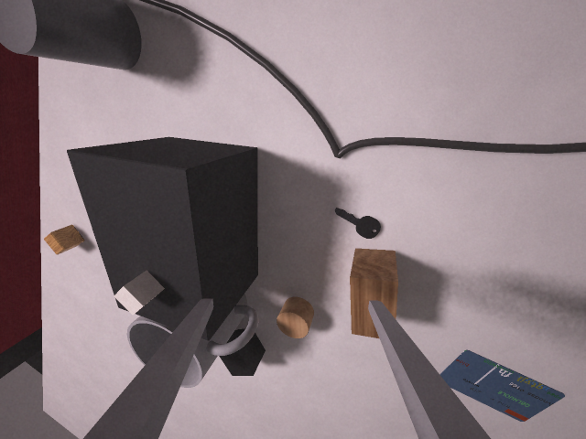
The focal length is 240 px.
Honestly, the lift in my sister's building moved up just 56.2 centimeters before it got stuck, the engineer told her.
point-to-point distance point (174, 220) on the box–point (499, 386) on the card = 32.2 centimeters
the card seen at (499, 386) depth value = 23.1 centimeters
